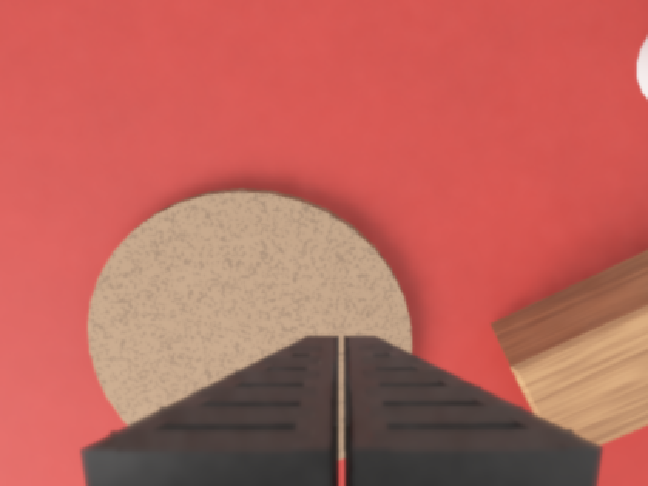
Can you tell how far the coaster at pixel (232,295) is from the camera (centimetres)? 19.8 cm.
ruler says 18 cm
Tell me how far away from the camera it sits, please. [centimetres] 18 cm.
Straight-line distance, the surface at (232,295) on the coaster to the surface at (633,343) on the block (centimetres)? 10.4 cm.
